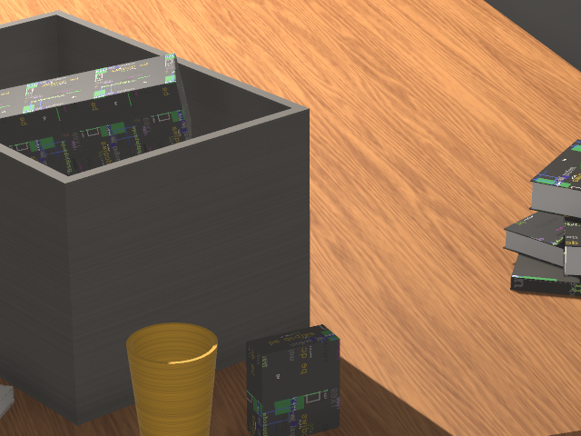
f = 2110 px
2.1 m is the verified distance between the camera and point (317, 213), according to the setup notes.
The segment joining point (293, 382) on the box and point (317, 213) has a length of 0.5 m.
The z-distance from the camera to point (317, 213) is 2.1 m.
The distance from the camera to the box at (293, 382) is 1.7 m.
